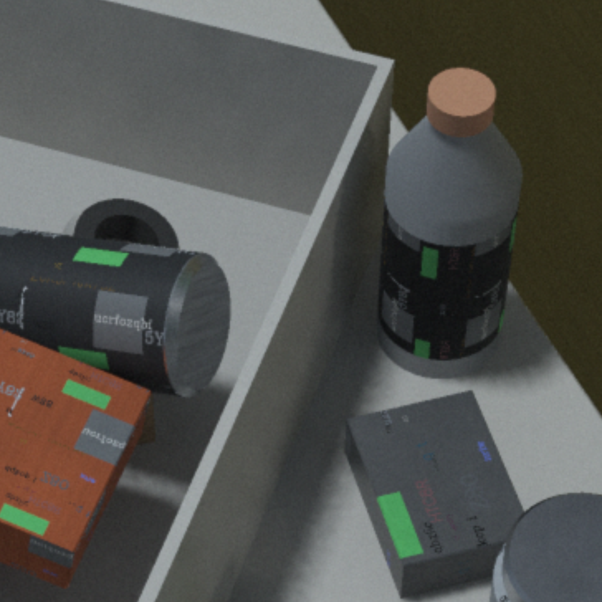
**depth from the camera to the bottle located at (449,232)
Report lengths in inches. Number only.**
40.2

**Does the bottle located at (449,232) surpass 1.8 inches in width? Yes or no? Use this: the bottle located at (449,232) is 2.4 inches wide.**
Yes.

